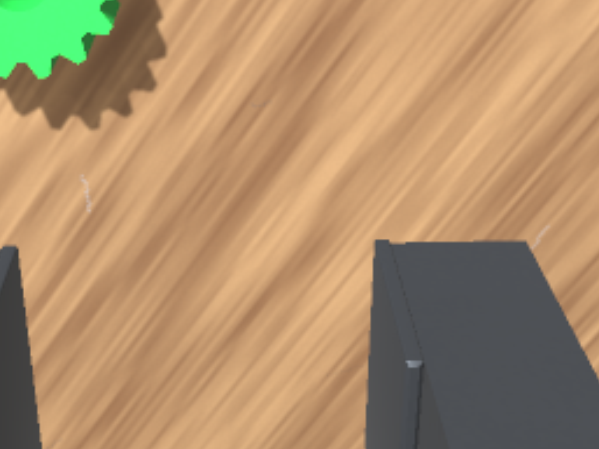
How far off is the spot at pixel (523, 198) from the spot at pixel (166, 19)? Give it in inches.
approx. 3 in
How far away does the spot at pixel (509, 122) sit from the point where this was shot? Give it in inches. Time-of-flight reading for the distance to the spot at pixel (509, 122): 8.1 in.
8.1 in
